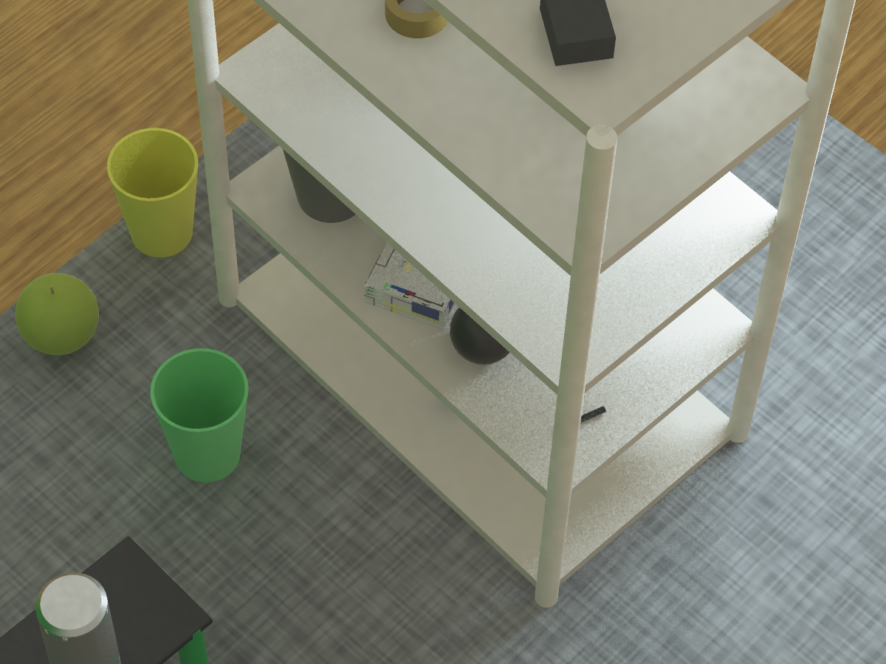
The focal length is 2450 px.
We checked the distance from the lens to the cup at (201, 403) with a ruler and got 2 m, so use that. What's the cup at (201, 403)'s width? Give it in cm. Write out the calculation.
Depth ≈ 200.0 cm (given)
Opposite edges: (154, 409), (244, 420)
Size in the image = sqrt((244 - 154)^2 + (420 - 409)^2) = 91 px
Physical size = depth * size in the image / focal length = 200.0 * 91 / 2450 = 7.4 cm
